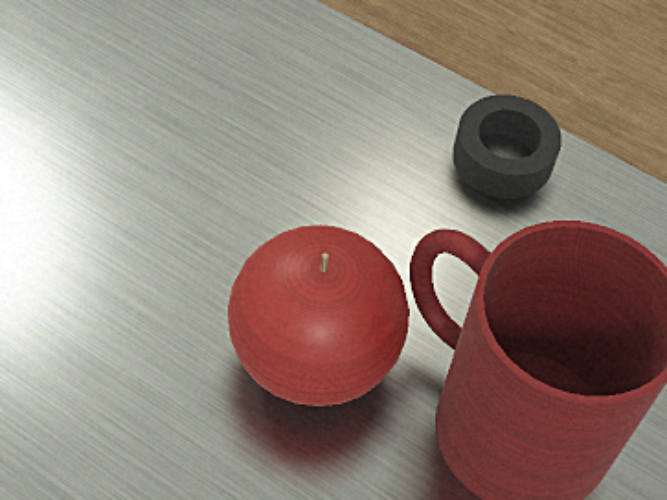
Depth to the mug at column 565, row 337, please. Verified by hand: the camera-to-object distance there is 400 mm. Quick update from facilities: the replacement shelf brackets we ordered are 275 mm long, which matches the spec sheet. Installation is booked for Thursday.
It's 400 mm away.

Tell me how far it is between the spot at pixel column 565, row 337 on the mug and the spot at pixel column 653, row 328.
It comes to 47 mm.

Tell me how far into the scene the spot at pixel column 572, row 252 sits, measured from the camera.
It's 362 mm away.

